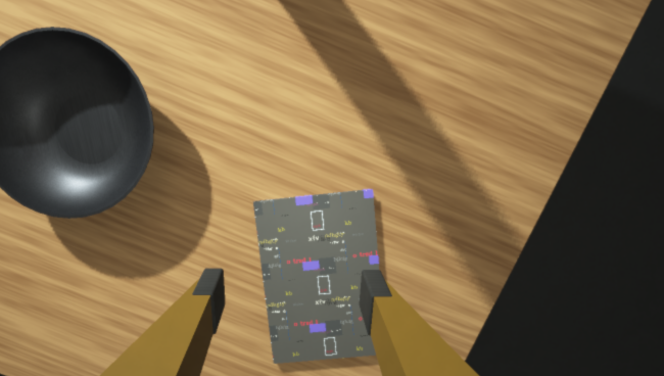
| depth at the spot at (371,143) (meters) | 0.429 |
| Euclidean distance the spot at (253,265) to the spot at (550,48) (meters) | 0.414 |
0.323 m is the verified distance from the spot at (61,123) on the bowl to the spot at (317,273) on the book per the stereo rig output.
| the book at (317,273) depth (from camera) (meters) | 0.399 |
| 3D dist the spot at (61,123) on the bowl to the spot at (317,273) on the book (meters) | 0.323 |
